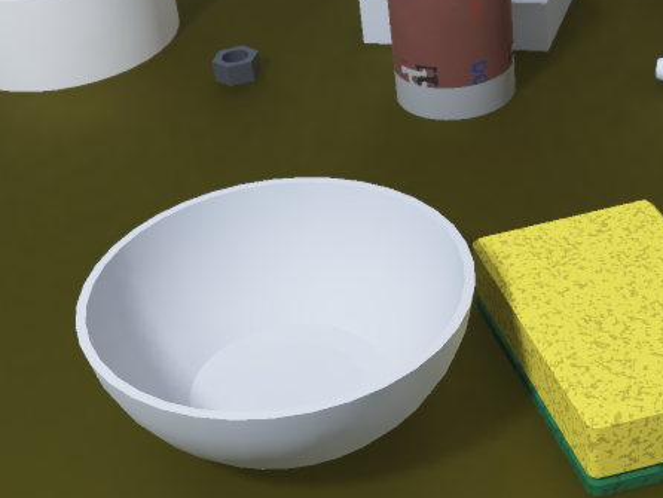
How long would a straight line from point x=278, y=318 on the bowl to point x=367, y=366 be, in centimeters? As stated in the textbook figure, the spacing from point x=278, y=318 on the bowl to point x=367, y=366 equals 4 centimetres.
4 centimetres.
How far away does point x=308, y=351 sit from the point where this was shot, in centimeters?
44 centimetres.
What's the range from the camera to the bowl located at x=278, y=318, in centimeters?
45 centimetres.
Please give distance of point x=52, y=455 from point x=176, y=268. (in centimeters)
8 centimetres.
